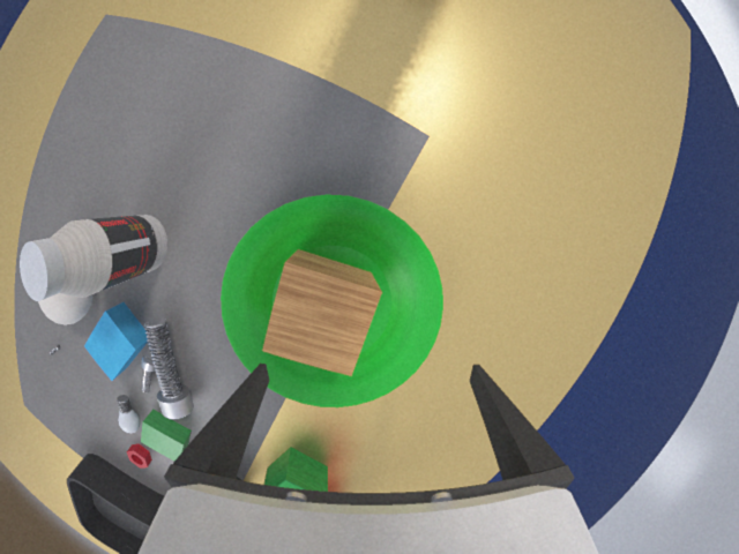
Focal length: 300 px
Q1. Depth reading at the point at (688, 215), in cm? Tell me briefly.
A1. 131.9cm from the camera.

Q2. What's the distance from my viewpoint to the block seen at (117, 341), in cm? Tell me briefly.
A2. About 18cm from the camera.

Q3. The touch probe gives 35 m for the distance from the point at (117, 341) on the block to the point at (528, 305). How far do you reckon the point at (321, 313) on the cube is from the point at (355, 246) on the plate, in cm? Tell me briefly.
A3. My estimate is 6.5cm.

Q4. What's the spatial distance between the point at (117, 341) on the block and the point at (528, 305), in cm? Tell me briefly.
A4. It looks closer to 34.7cm, so I'd double-check that 35 m.

